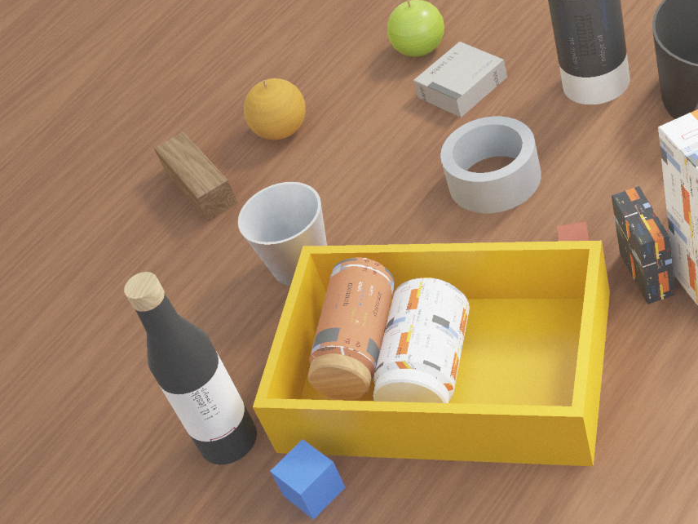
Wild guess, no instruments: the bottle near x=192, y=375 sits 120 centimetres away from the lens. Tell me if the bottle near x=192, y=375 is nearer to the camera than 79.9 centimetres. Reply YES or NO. NO.
